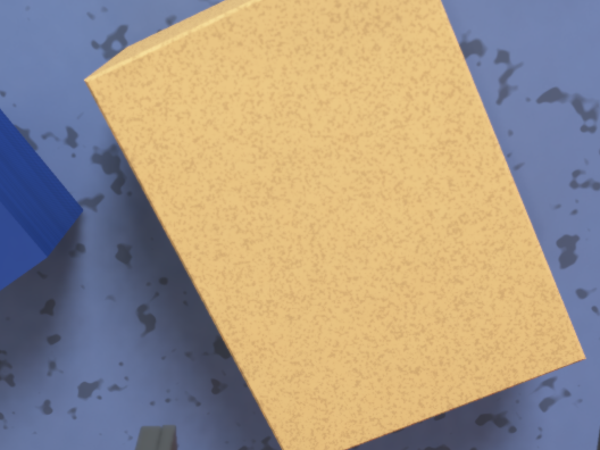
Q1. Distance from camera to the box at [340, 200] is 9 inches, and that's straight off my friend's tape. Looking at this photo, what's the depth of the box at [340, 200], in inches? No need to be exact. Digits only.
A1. 9

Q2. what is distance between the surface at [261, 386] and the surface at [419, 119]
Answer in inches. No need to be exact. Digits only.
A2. 3

